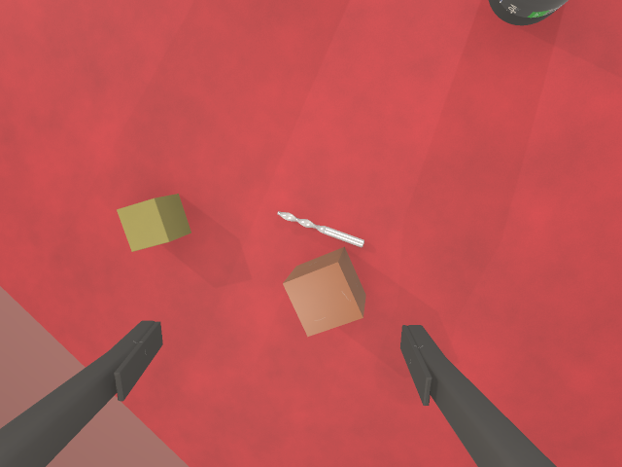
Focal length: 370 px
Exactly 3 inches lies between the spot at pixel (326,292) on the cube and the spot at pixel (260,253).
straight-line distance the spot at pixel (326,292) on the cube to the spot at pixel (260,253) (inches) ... 3
